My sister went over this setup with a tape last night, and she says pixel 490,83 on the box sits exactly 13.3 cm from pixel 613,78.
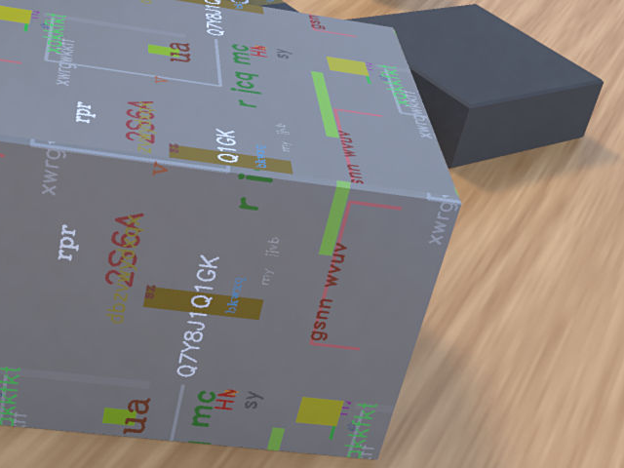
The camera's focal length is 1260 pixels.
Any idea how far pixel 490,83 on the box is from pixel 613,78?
13.3 cm.
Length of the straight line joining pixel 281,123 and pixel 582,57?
About 34.8 cm.
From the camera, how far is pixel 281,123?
About 30.3 cm.
